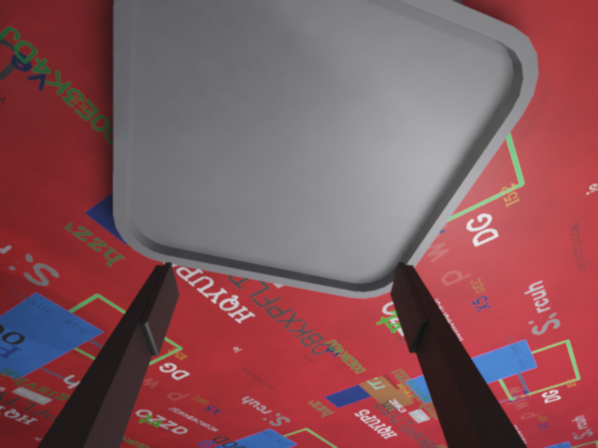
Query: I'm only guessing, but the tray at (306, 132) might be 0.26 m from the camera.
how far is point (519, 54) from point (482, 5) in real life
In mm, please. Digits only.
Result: 29
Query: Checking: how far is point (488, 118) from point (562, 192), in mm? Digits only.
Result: 88
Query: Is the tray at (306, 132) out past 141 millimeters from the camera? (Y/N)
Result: Y
